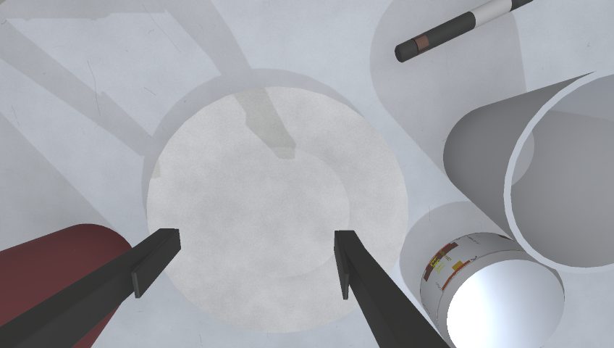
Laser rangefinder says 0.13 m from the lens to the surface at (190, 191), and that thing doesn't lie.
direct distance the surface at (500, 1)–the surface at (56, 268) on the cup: 0.204 m
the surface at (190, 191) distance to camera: 0.13 m
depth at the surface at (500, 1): 0.117 m
